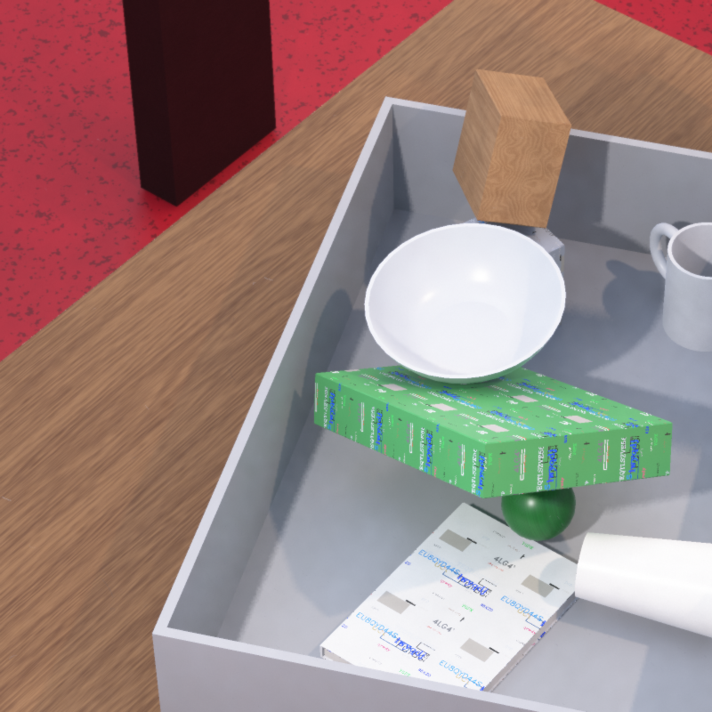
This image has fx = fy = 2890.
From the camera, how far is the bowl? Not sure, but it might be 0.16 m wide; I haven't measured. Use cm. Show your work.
Actual span ≈ 15.4 cm
Edges: (365, 303), (564, 303)
Span in the image = 564 - 365 = 199 px
Distance = focal length × actual span / span in the image = 2890 × 15.4 / 199 = 223.6 cm
